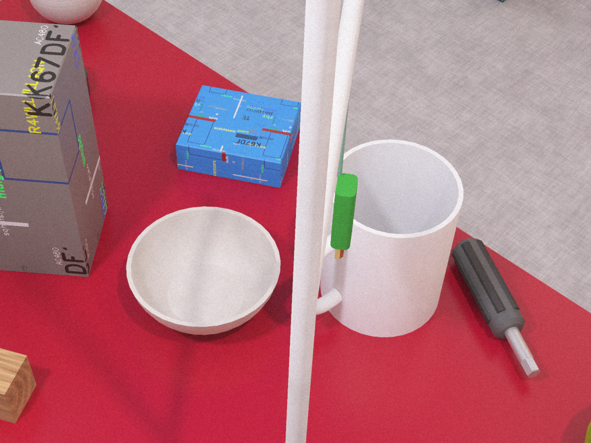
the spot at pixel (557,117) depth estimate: 171.4 cm
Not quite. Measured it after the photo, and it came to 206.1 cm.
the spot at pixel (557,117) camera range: 206.1 cm
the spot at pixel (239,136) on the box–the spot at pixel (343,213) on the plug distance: 31 cm
